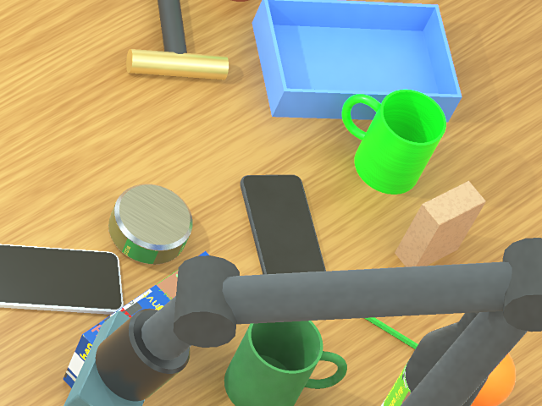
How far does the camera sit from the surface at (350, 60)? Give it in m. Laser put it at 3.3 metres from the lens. It's 3.3 metres.
